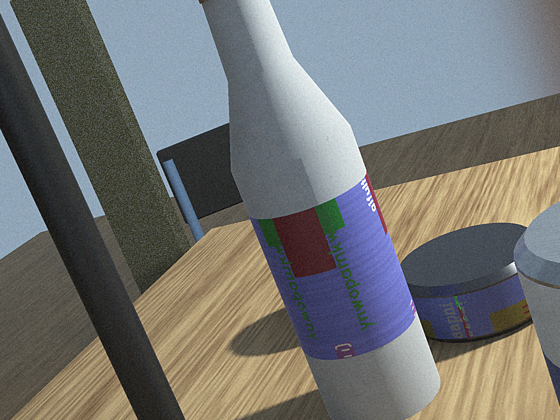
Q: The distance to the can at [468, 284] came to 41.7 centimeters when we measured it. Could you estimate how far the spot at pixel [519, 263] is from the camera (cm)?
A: 21.8 centimeters
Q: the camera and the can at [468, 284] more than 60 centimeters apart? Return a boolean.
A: false
